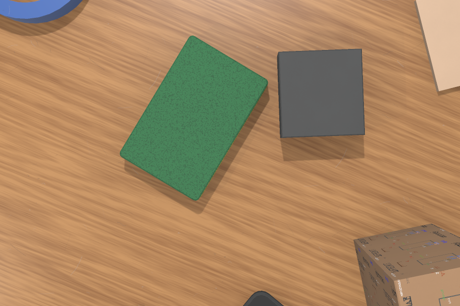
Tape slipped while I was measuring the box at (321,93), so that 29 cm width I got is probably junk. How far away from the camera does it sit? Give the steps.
Real size ≈ 6.3 cm
Edges: (278, 94), (363, 91)
Size in the image = √((363 - 278)² + (94 - 91)²) = 85 px
Focal length ≈ 760 px
Distance from the camera = focal length · real size / size in the image = 760 · 6.3 / 85 = 56.3 cm
